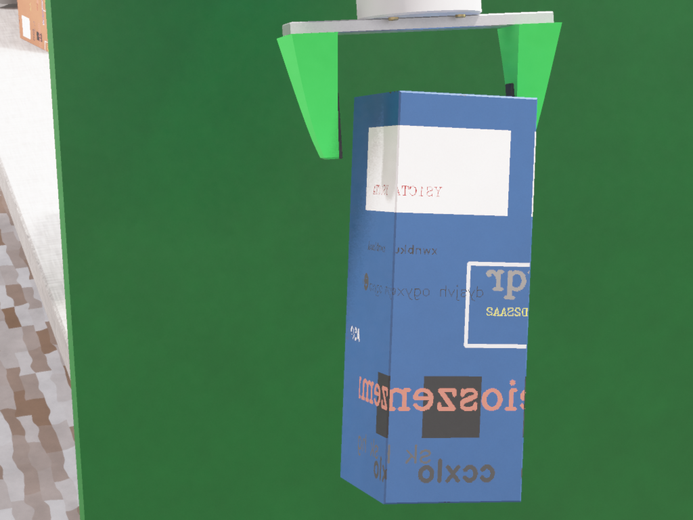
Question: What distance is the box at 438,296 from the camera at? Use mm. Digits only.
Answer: 802

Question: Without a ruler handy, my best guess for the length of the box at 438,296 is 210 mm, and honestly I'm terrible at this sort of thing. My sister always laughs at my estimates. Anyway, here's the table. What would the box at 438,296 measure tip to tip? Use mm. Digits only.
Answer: 192

